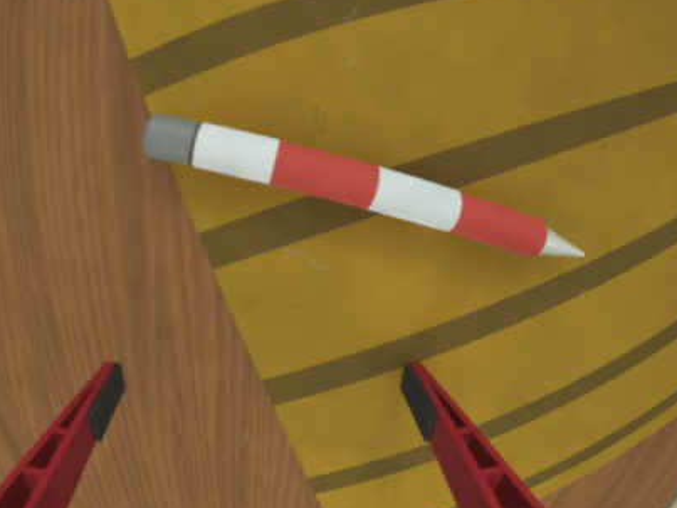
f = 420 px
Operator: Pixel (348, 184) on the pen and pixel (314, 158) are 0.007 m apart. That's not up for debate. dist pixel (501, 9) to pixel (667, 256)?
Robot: 0.083 m
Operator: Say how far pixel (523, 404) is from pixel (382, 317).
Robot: 0.053 m
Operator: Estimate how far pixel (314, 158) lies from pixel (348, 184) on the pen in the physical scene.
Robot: 0.007 m
